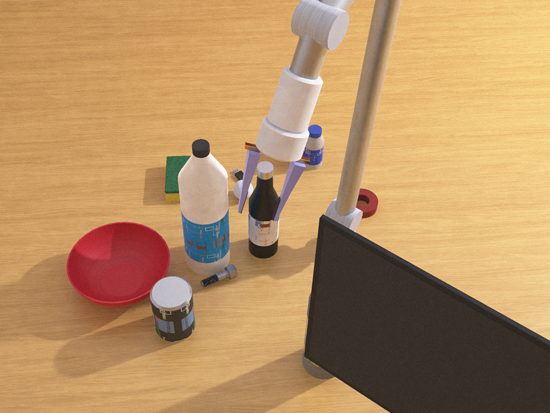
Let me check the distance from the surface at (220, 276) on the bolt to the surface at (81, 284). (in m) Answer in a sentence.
The surface at (220, 276) on the bolt and the surface at (81, 284) are 0.26 m apart.
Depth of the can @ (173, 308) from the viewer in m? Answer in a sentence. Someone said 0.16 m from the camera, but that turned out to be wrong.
The distance between the lens and the can @ (173, 308) is 1.26 m.
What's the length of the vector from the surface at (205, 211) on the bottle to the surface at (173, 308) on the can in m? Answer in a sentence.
The straight-line distance between the surface at (205, 211) on the bottle and the surface at (173, 308) on the can is 0.18 m.
